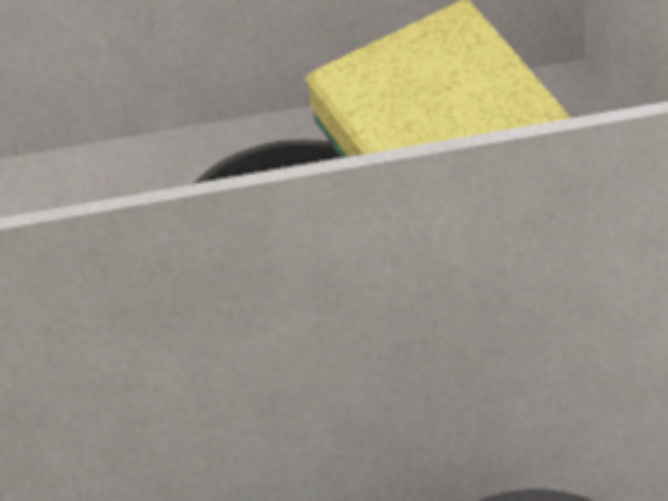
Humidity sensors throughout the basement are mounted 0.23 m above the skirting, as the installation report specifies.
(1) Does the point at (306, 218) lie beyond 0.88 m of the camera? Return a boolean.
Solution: false
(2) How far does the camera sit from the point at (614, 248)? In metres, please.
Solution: roughly 0.68 m
